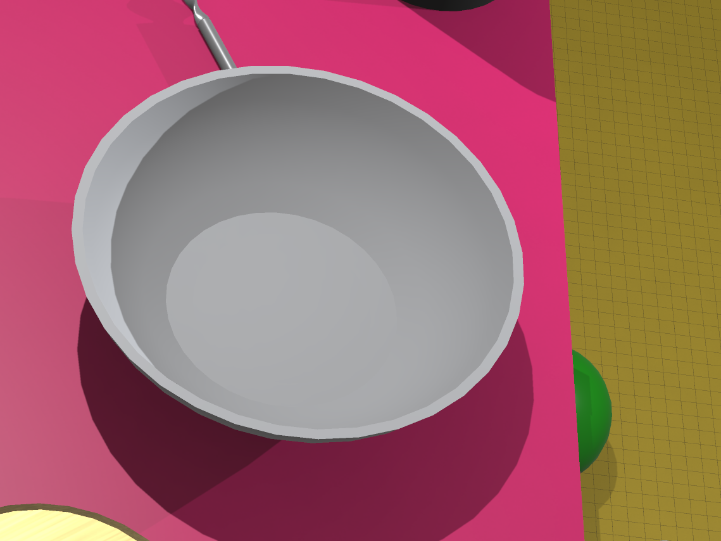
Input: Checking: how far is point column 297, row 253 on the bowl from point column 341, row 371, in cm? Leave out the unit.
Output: 4.2
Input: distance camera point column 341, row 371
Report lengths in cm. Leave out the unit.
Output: 61.5
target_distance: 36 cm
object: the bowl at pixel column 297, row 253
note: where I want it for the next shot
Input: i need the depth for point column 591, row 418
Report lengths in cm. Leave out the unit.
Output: 103.6
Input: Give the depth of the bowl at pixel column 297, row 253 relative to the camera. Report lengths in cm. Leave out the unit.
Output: 63.6
